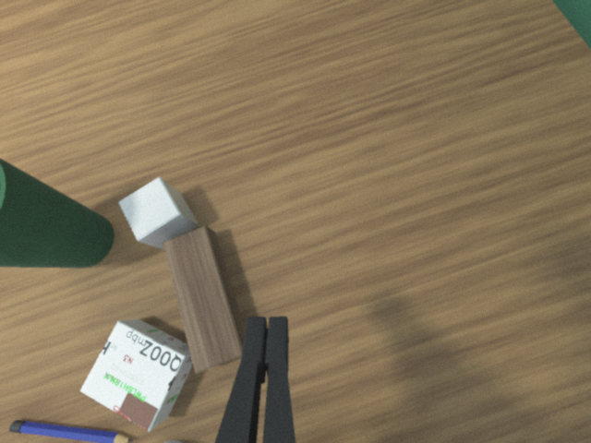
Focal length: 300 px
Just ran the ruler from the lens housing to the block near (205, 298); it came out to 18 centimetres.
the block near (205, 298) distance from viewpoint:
18 centimetres.
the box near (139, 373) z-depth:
17 centimetres.
